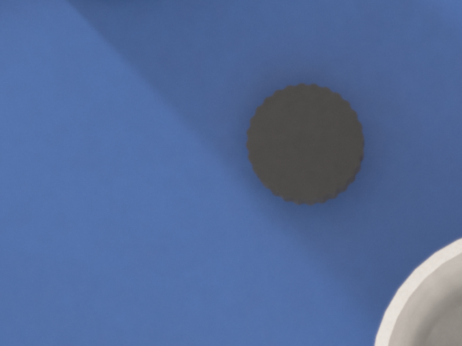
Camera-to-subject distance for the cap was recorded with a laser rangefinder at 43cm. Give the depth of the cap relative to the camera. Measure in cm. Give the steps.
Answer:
Depth = 43.0 cm (your figure)
Answer: 43.0 cm
